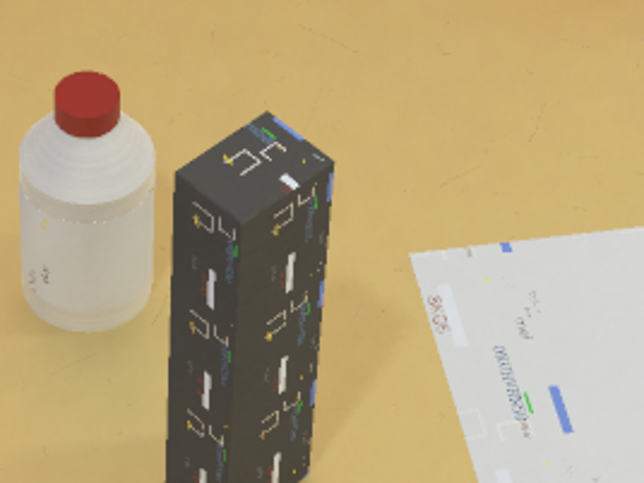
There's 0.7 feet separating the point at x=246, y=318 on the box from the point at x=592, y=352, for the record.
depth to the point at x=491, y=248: 4.2 feet
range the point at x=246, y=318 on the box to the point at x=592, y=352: 0.7 feet
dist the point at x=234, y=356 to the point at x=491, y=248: 0.7 feet
